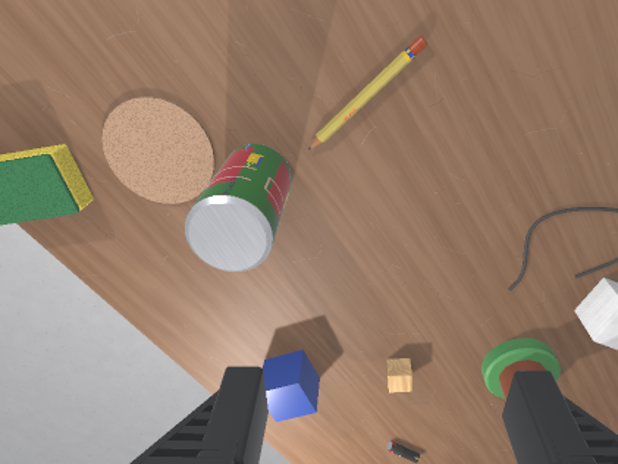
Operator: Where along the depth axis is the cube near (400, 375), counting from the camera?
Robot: 52.5 centimeters
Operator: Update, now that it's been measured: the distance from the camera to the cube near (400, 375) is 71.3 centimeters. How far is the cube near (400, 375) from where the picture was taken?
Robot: 71.3 centimeters
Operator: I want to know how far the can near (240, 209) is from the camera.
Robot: 44.7 centimeters
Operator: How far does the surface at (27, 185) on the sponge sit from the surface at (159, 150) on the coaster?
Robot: 16.7 centimeters
